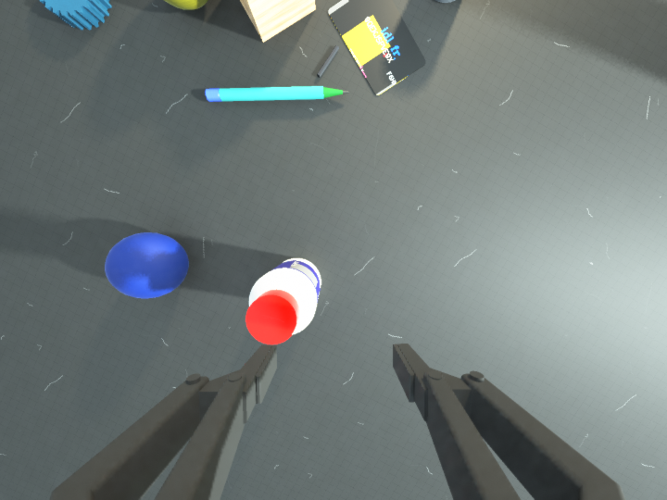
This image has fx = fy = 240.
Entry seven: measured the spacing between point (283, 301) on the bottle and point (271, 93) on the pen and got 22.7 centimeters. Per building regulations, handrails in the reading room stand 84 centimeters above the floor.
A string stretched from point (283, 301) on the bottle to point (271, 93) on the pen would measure 22.7 centimeters.
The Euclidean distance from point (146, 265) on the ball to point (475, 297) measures 35.9 centimeters.
